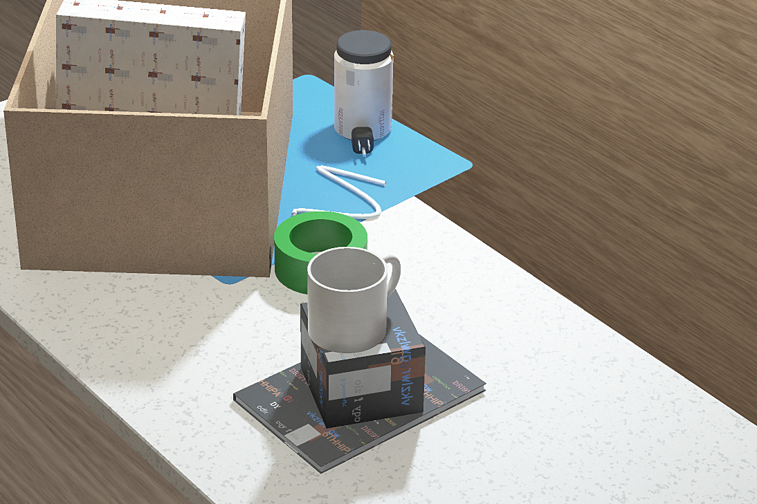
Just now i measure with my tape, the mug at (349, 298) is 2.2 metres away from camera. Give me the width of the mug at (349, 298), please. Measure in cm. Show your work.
Distance = 220.0 cm, as given
Edge pixels: (308, 300), (386, 300)
Apparent size = 386 - 308 = 78 px
Focal length: about 1930 px
Physical size = distance * apparent size / focal length = 220.0 * 78 / 1930 = 8.9 cm
